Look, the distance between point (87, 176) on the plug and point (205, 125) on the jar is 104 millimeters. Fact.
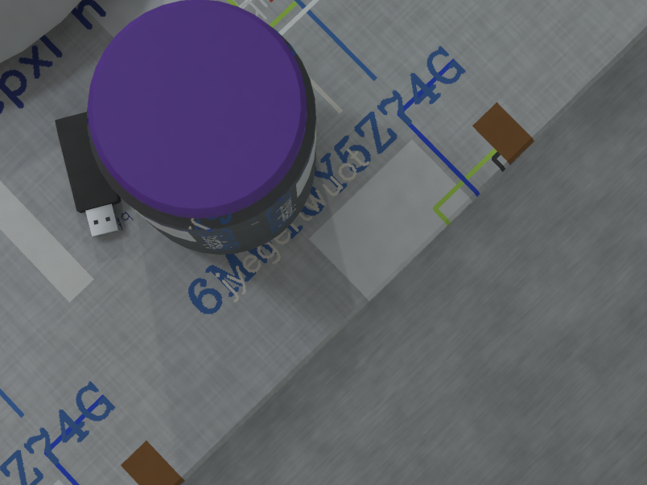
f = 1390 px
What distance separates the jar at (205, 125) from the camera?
348 millimeters

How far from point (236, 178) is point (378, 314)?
799 millimeters

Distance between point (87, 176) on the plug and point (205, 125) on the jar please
104 millimeters

